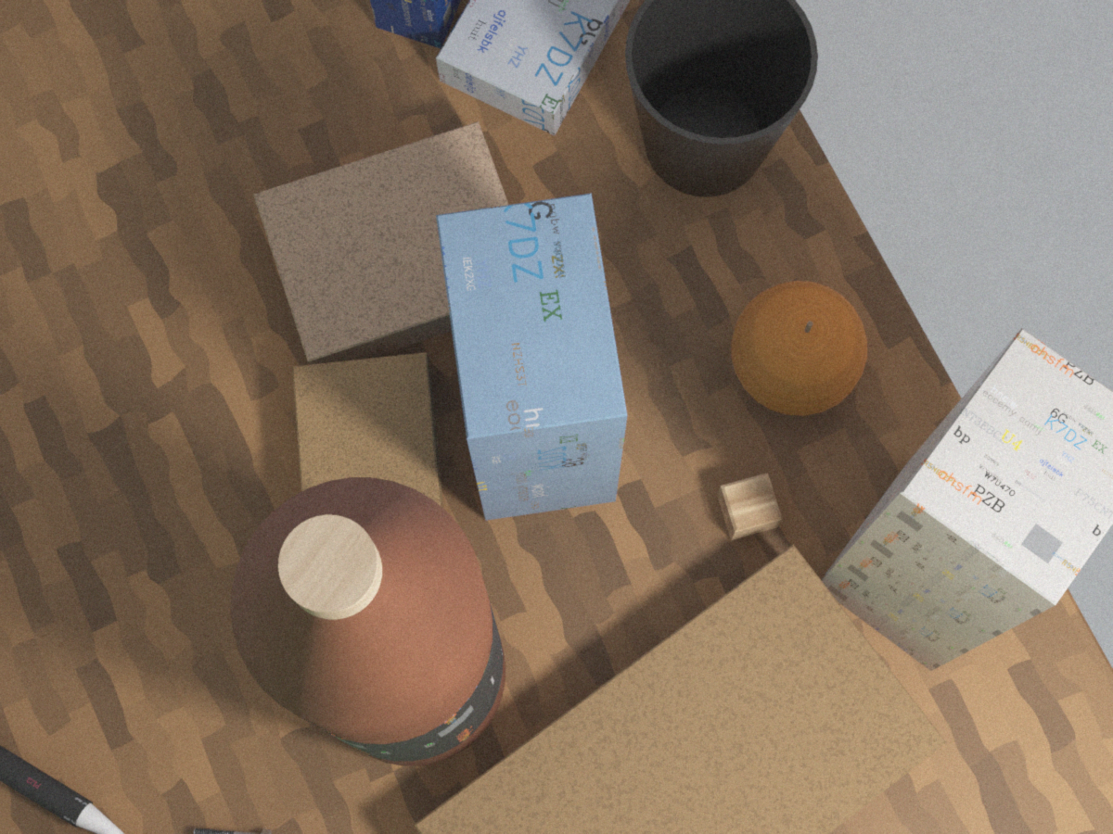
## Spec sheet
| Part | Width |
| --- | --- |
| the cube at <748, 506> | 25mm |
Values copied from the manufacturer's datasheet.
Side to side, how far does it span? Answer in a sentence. You said it's 25mm.
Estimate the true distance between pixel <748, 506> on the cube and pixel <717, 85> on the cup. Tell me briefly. Straight line: 220mm.
